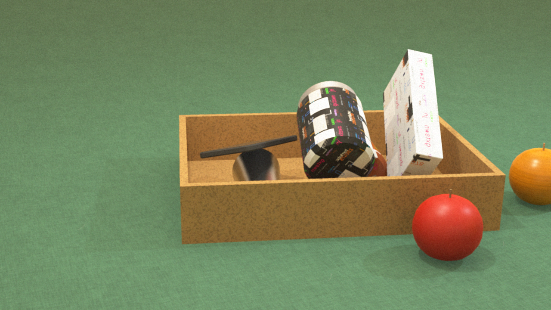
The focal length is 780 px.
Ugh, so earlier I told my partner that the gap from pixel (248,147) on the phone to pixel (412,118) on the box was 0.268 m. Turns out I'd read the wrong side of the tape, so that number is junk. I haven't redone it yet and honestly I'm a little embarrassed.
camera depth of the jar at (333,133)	0.948 m.
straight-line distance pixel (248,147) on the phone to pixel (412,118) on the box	0.214 m.
